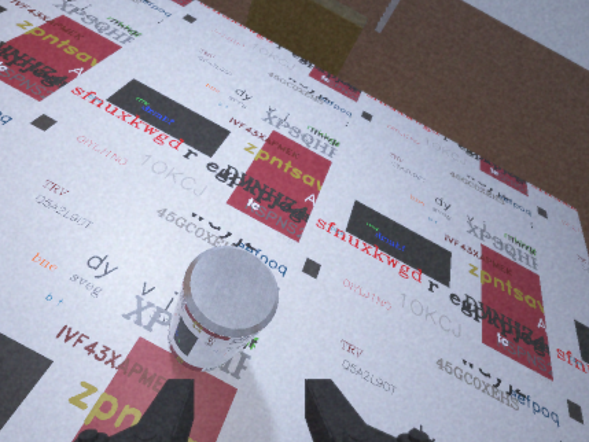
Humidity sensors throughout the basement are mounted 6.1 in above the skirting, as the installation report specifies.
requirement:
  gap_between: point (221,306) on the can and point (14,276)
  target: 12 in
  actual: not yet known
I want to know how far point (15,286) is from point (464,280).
Close to 21.2 in.

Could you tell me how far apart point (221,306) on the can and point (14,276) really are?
Close to 8.4 in.

